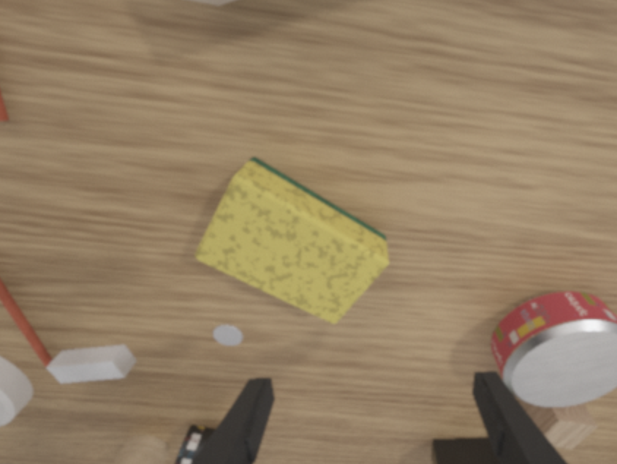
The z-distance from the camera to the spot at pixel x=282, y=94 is 7 inches.
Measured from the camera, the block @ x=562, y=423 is 8 inches away.
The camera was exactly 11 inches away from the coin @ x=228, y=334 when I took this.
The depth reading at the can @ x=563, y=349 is 8 inches.
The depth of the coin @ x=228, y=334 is 11 inches.
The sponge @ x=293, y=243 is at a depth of 7 inches.
